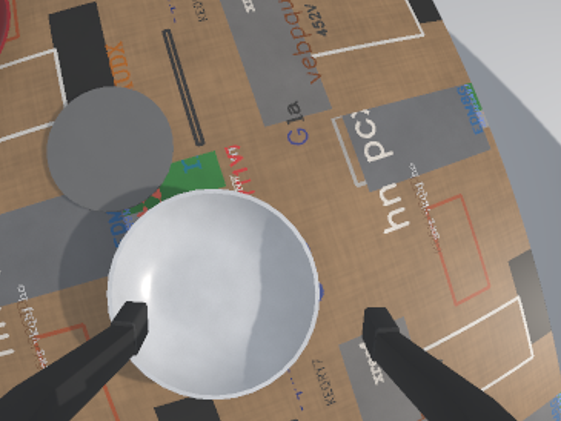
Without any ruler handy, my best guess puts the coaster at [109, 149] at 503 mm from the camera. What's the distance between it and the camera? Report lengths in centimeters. 31.3 cm
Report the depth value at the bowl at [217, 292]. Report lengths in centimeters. 31.7 cm
